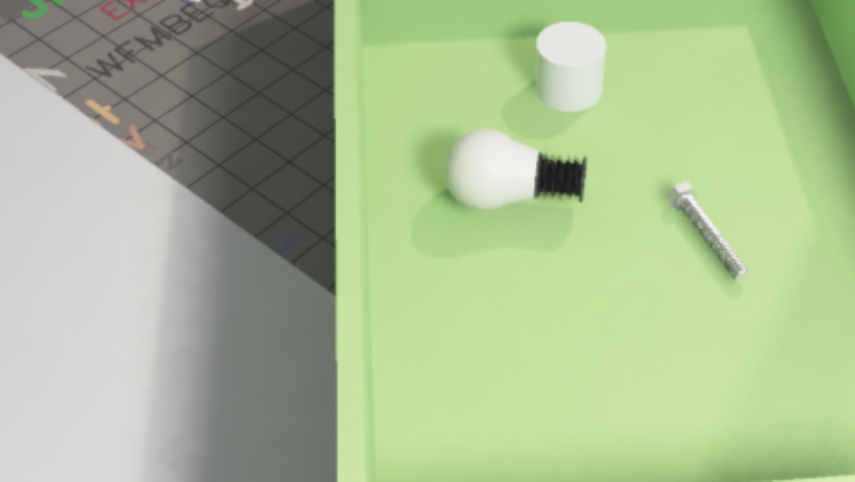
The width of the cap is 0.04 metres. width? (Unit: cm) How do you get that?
Real span ≈ 4.0 cm (as stated)
There's nothing to calculate: the width is 4.0 cm.
